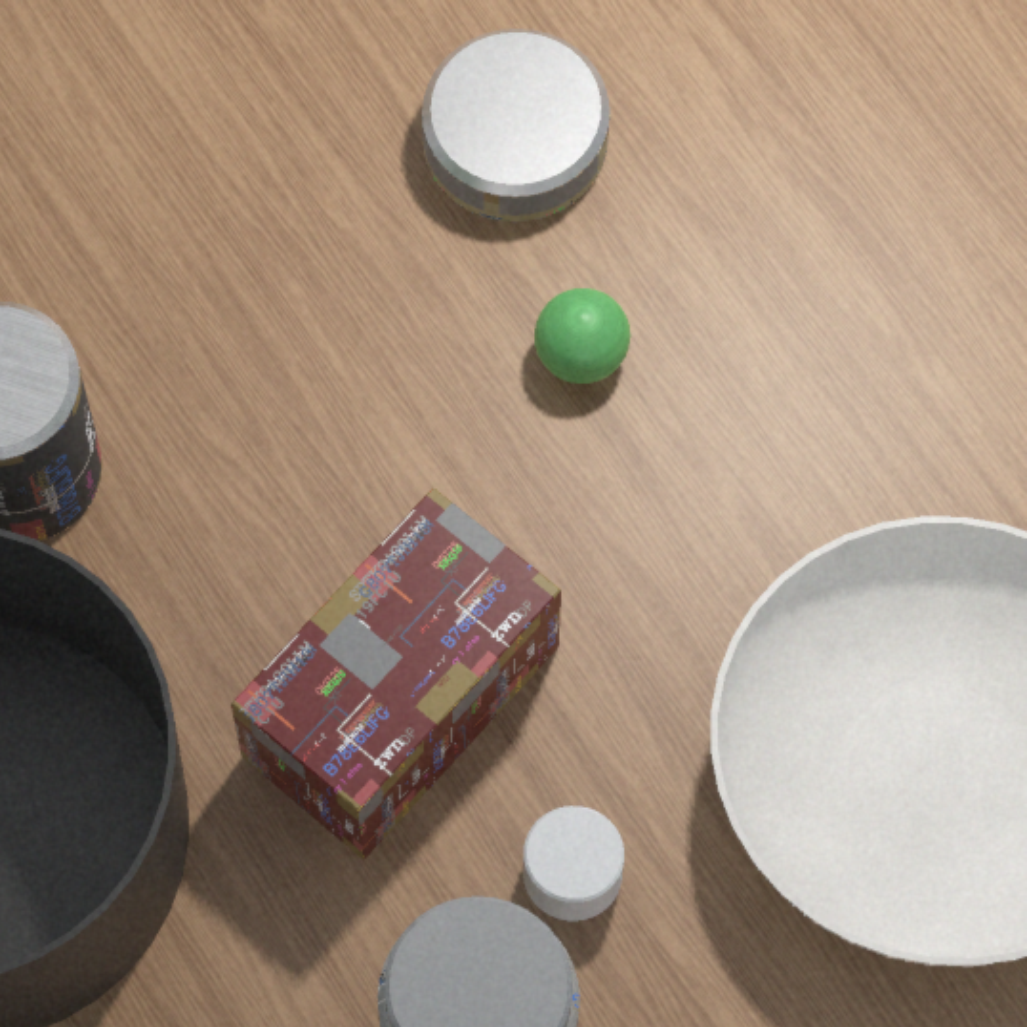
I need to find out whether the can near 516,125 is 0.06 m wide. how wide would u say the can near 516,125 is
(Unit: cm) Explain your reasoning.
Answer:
Depth ~ 174.1 cm
Edge pixels: (422, 125), (607, 125)
Size in the image = 607 - 422 = 185 px
Focal length ~ 3840 px
Actual size = depth * size in the image / focal length = 174.1 * 185 / 3840 = 8.4 cm
